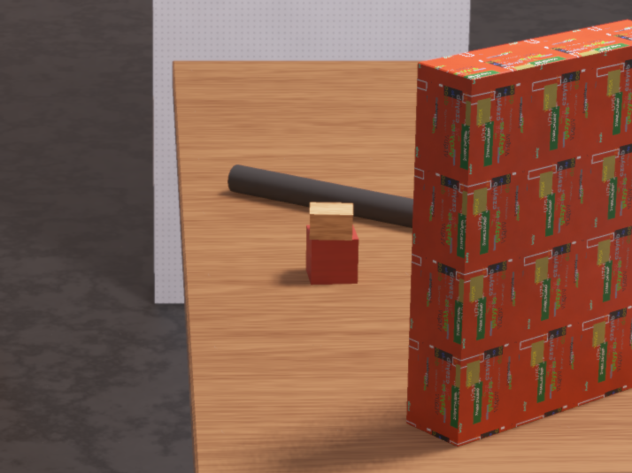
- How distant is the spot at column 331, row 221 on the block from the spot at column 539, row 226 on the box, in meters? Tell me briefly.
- It's about 0.32 m.
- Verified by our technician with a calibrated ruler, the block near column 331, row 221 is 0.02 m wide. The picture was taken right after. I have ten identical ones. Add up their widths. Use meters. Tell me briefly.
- That comes to 0.2 m.
